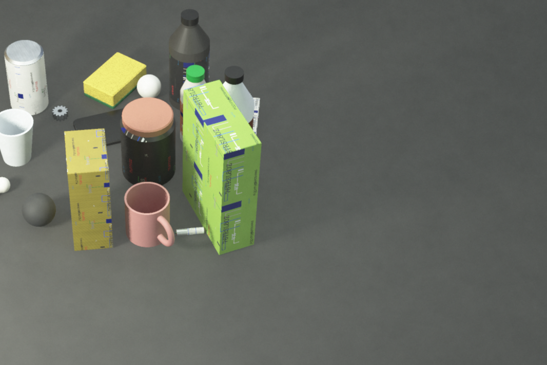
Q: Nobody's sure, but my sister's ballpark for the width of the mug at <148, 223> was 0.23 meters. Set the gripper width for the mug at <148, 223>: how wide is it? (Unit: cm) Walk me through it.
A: Depth ≈ 184.7 cm
Opposite edges: (125, 215), (169, 213)
Span in pixels = √((169 − 125)² + (215 − 213)²) = 44 px
Focal length ≈ 1190 px
Physical span = depth × span in pixels ÷ focal length = 184.7 × 44 ÷ 1190 = 6.8 cm
